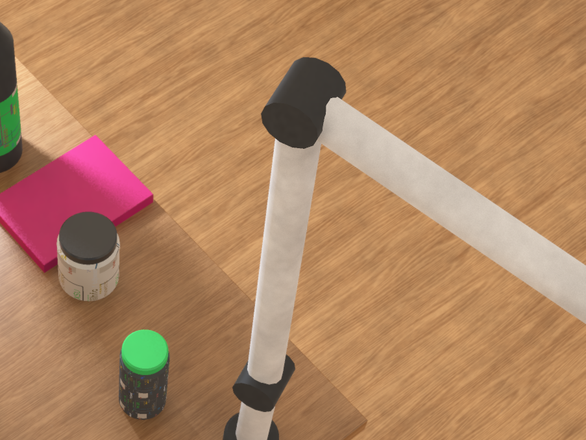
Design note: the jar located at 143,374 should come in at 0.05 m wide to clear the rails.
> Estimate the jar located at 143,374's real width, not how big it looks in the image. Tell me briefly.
The jar located at 143,374 has a width of 0.06 m.
